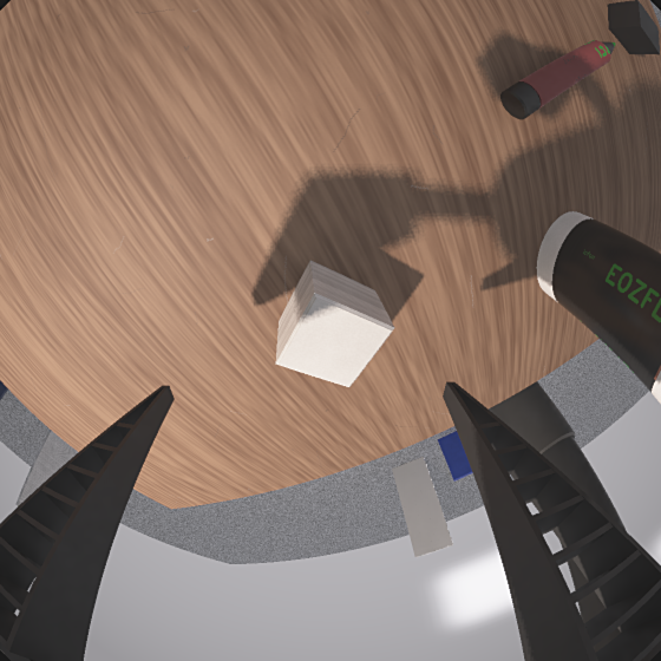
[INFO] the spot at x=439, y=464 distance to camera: 78.8 in
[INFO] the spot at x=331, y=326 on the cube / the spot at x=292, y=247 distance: 1.7 in
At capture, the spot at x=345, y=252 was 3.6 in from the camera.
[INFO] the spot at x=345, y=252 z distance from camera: 3.6 in
